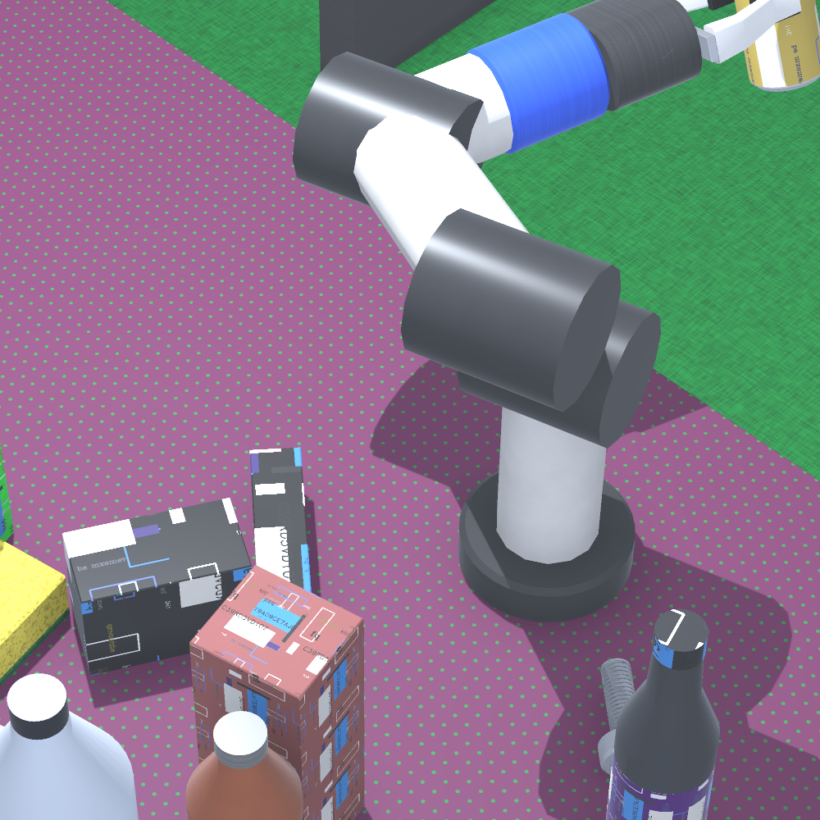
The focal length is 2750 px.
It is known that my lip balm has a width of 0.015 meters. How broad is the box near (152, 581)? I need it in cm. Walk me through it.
Depth ~ 176.2 cm
Edges: (71, 605), (251, 565)
Size in pixels = sqrt((251 - 71)**2 + (605 - 565)**2) = 184 px
True size = depth * size in pixels / focal length = 176.2 * 184 / 2750 = 11.8 cm
